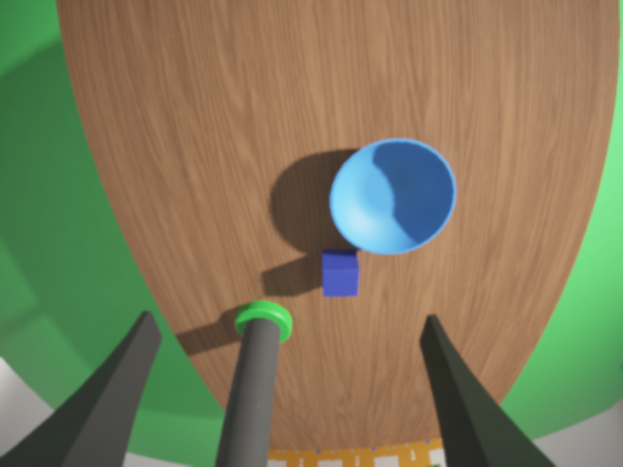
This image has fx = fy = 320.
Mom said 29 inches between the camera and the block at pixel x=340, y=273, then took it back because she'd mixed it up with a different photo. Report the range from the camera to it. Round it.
15 inches
